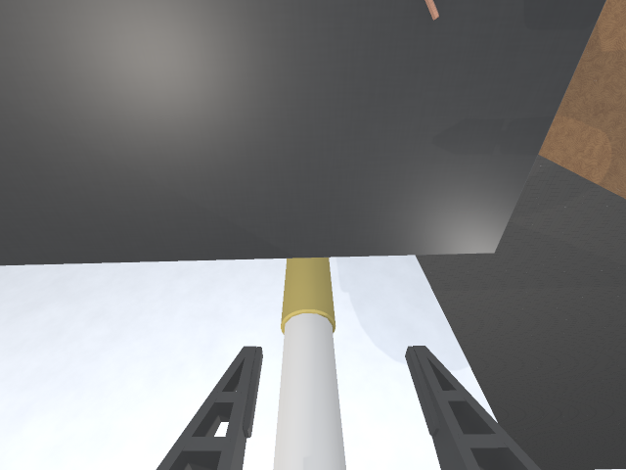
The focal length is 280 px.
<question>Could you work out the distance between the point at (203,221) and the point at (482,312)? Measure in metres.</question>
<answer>1.927</answer>
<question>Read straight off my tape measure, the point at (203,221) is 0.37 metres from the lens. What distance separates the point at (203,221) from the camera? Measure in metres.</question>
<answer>0.37</answer>
